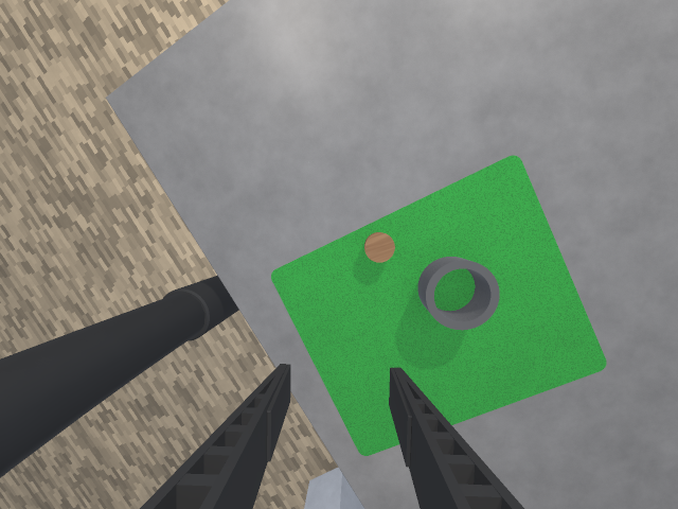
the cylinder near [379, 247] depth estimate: 37.3 cm
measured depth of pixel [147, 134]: 40.8 cm
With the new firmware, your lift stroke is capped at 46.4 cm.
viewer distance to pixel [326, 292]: 41.2 cm
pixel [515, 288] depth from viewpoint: 38.7 cm
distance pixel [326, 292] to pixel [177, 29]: 130.9 cm
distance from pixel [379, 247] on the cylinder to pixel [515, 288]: 22.1 cm
